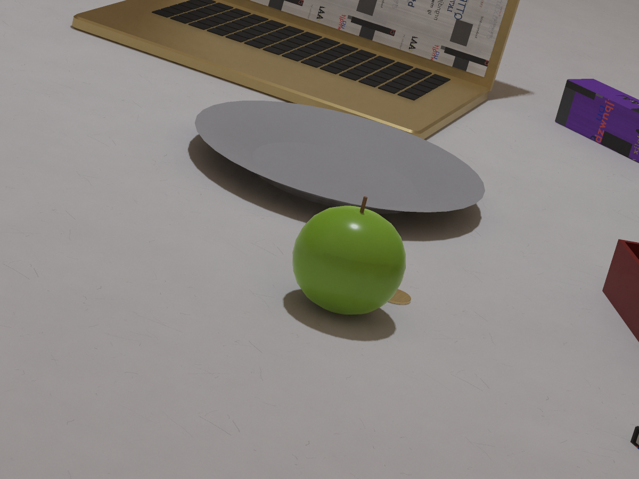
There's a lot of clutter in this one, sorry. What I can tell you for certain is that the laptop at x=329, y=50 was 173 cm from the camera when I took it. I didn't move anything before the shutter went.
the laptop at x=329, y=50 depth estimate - 173 cm
